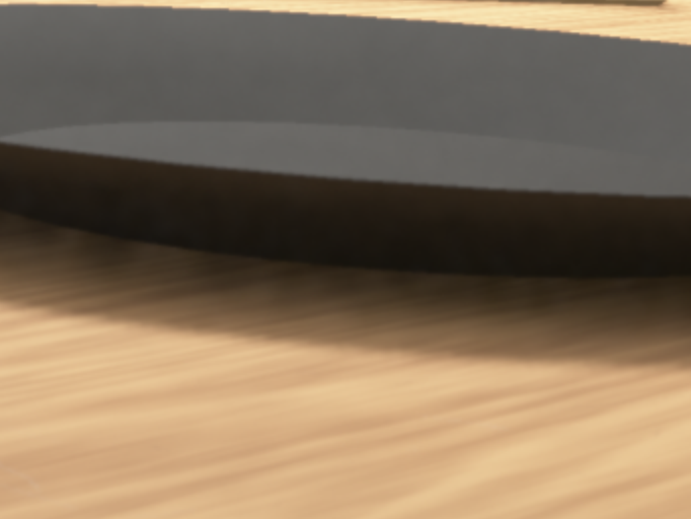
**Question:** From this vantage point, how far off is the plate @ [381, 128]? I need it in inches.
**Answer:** Approximately 27.7 inches

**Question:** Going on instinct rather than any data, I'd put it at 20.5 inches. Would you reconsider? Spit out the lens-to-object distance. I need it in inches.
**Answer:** Approximately 27.7 inches

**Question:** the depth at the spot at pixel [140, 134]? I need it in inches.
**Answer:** Approximately 26.4 inches

